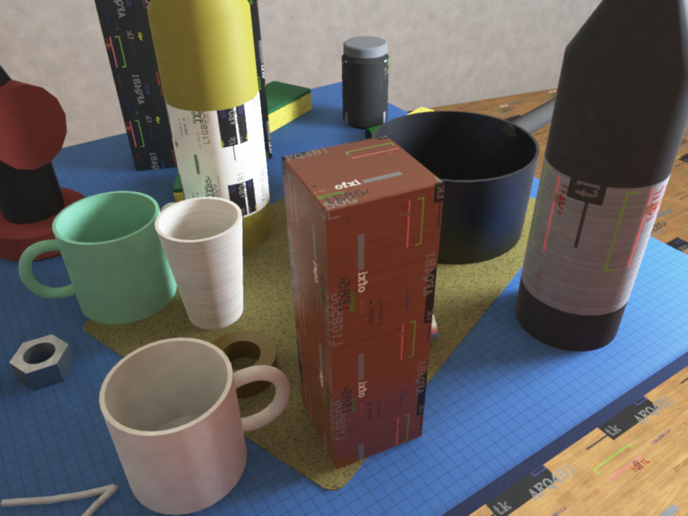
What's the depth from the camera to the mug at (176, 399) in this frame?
0.433m

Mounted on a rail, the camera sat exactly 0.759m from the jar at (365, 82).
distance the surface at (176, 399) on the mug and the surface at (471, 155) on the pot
0.401m

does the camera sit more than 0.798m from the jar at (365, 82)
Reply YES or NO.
NO

